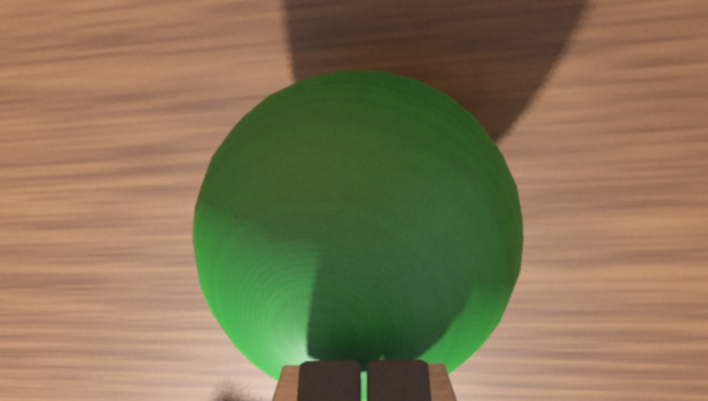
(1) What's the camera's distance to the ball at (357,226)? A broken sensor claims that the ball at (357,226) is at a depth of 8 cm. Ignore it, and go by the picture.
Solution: Around 10.9 cm.
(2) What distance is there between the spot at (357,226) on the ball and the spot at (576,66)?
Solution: Around 7.2 cm.
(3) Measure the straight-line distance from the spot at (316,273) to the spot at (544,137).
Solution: Around 7.5 cm.
